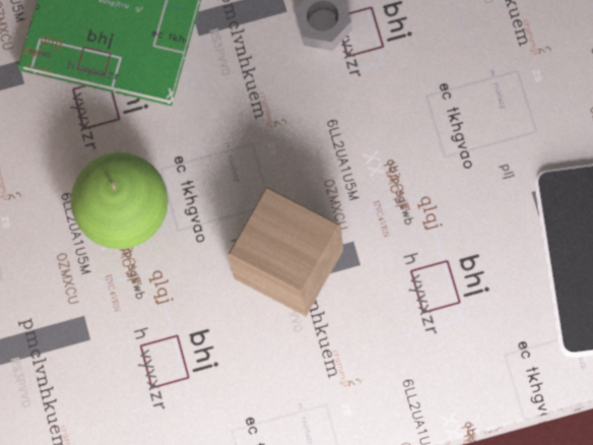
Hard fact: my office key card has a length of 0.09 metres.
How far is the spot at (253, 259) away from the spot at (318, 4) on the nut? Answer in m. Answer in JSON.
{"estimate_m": 0.23}

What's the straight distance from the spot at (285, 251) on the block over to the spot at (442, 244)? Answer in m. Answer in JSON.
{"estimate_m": 0.14}

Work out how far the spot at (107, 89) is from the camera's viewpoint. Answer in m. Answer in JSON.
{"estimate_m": 1.97}

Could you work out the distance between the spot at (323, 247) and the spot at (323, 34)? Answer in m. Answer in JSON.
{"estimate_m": 0.19}

